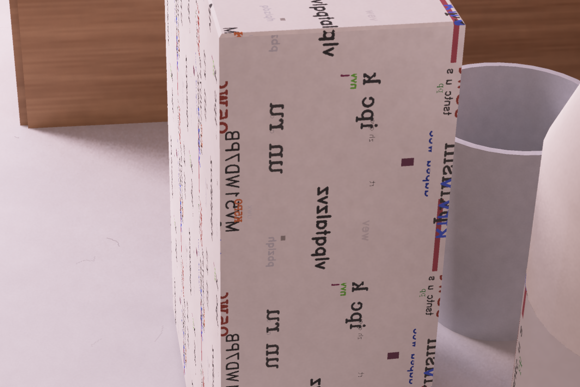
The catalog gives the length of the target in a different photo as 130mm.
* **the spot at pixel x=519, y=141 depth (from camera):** 583mm
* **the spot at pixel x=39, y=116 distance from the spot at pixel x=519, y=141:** 254mm
